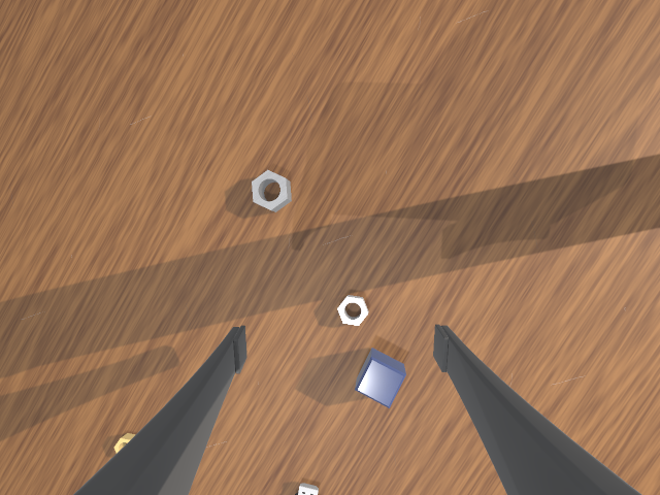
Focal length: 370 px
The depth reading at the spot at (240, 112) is 28.4 centimeters.
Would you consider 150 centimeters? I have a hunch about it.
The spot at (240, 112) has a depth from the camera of 28.4 centimeters.
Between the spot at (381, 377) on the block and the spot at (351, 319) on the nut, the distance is 4.4 centimeters.
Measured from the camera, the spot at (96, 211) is 29.9 centimeters away.
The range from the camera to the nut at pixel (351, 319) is 26.2 centimeters.
